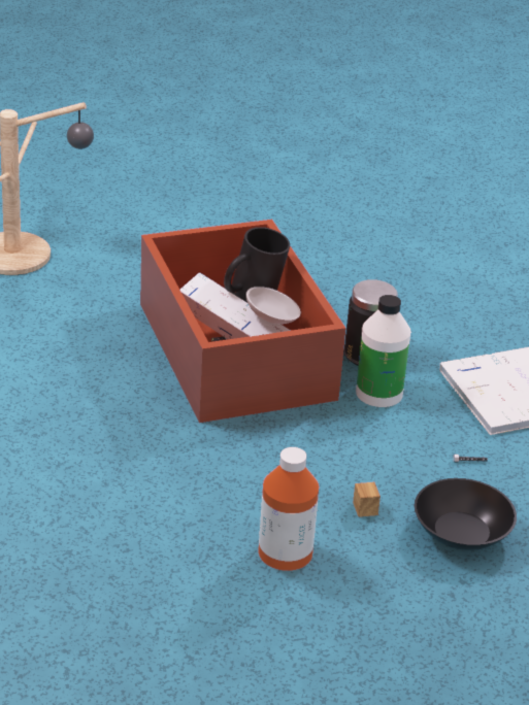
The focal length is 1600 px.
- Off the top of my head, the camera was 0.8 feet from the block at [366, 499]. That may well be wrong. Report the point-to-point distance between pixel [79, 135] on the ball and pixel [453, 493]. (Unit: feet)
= 2.5
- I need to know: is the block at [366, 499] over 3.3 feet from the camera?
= yes
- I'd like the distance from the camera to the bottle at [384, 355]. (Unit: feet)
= 7
